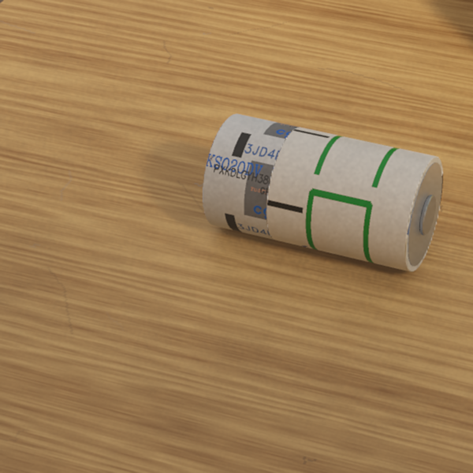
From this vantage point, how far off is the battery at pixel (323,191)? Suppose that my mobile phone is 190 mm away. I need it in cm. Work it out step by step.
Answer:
Actual span ≈ 3.2 cm
Endpoints: (309, 247), (334, 135)
Span in the image = sqrt((334 - 309)^2 + (247 - 135)^2) = 115 px
Focal length ≈ 1730 px
Distance from the camera = focal length * actual span / span in the image = 1730 * 3.2 / 115 = 48.1 cm
